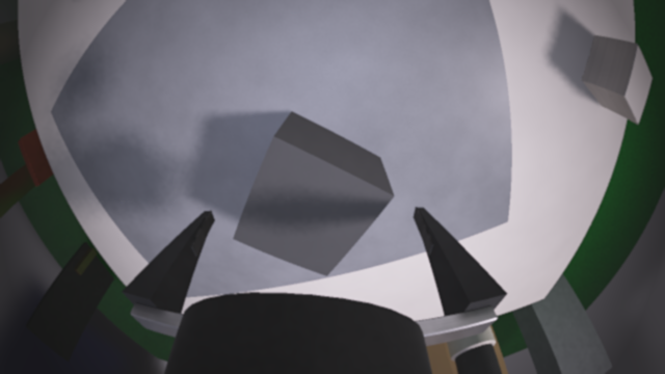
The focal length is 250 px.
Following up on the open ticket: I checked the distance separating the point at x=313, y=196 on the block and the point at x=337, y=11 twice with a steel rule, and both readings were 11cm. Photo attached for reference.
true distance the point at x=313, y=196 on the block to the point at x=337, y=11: 11cm
